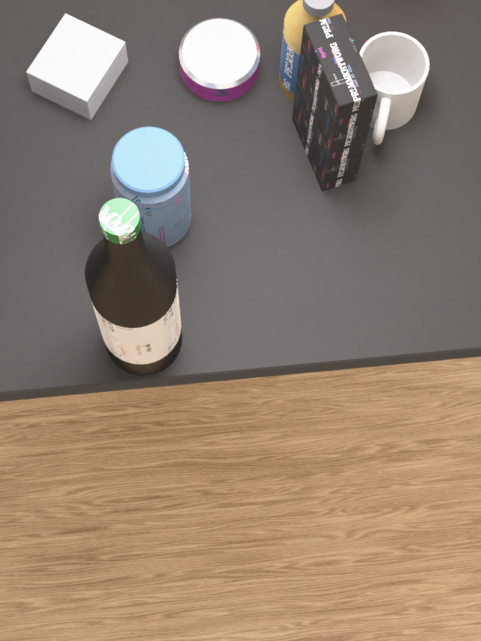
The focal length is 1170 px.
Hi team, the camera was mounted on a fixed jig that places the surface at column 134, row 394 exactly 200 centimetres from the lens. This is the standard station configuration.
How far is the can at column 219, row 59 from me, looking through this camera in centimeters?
121
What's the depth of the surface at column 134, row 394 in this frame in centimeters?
200
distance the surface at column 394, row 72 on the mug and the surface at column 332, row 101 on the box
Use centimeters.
22.3
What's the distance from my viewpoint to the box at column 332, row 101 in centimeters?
104.7
